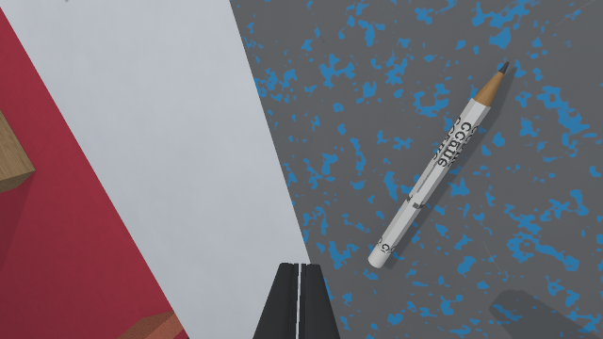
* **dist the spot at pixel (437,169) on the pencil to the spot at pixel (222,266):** 212 mm.
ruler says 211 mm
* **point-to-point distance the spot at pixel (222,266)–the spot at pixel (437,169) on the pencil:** 211 mm.
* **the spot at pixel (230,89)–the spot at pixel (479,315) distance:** 224 mm.
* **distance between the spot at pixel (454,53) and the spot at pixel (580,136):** 72 mm.
